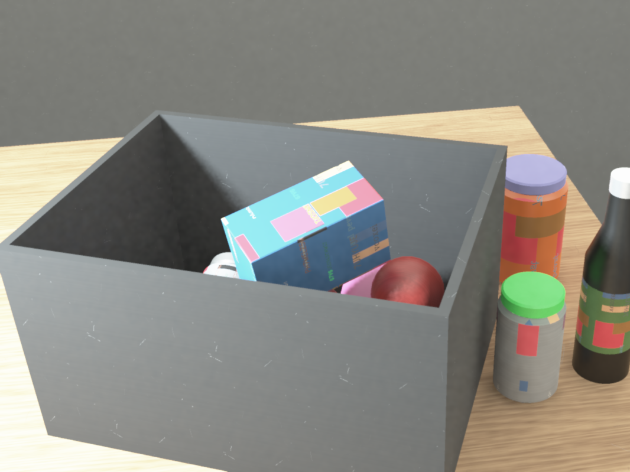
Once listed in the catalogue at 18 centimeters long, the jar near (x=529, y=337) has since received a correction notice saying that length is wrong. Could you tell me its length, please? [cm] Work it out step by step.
Depth ~ 90.0 cm
Edges: (522, 402), (535, 272)
Apparent size = sqrt((535 - 522)**2 + (402 - 272)**2) = 131 px
Focal length ~ 900 px
Actual size = depth * apparent size / focal length = 90.0 * 131 / 900 = 13.1 cm
